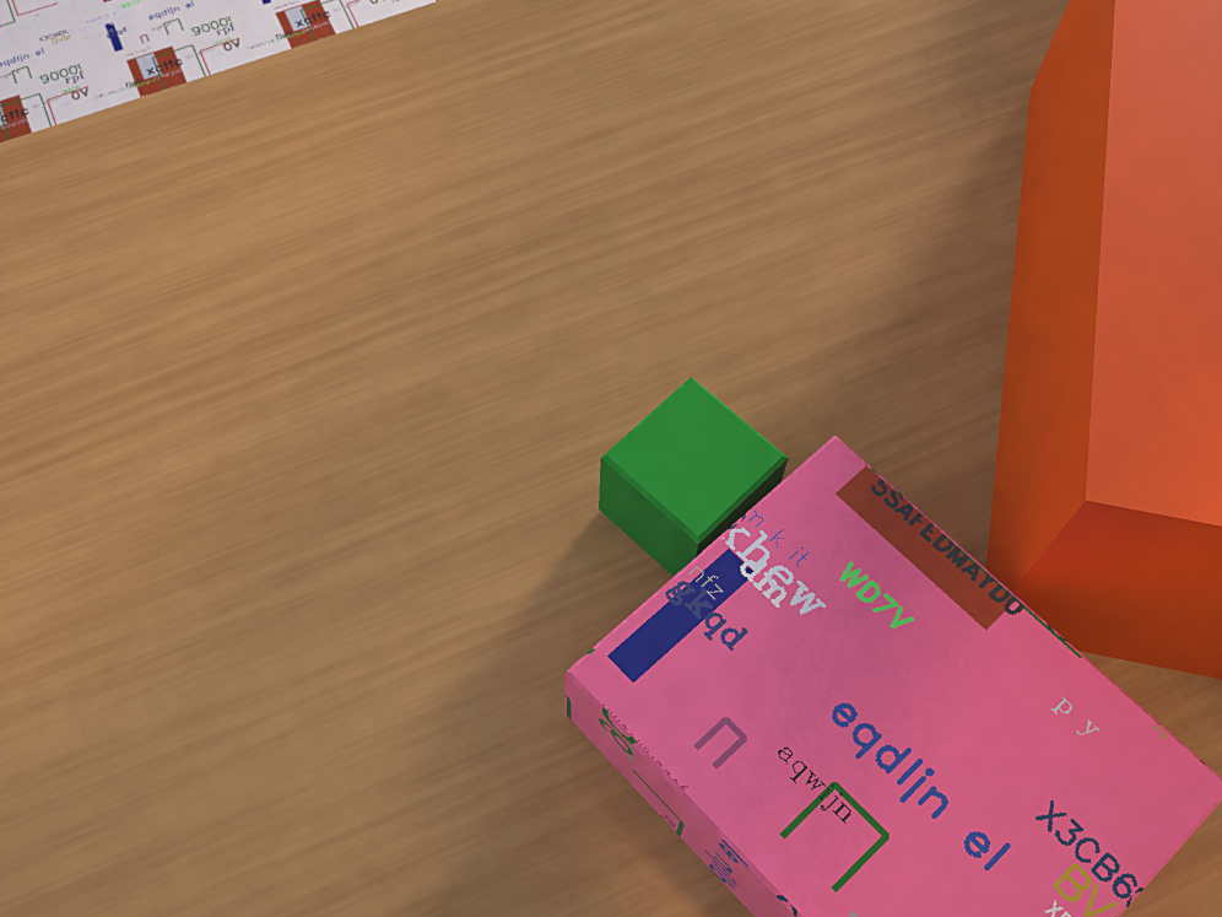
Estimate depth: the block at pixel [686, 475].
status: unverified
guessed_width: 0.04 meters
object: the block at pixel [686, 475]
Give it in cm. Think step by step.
True size ≈ 3.4 cm
Endpoints: (622, 531), (744, 422)
Apparent size = √((744 − 622)² + (531 − 422)²) = 164 px
Focal length ≈ 1360 px
Depth = focal length × true size / apparent size = 1360 × 3.4 / 164 = 28.2 cm
